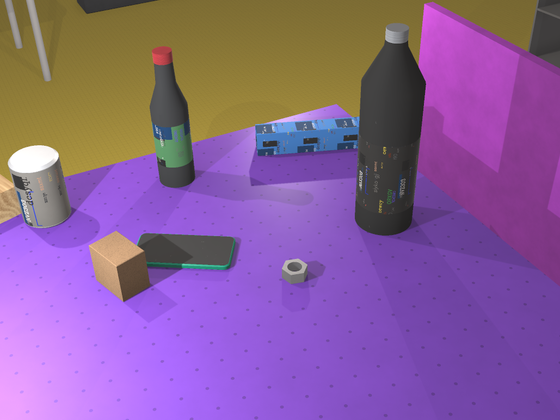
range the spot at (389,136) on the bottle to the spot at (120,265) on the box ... 402 mm
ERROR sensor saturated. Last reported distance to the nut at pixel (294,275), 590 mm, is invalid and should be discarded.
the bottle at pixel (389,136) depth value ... 1020 mm
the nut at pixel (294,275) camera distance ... 1029 mm
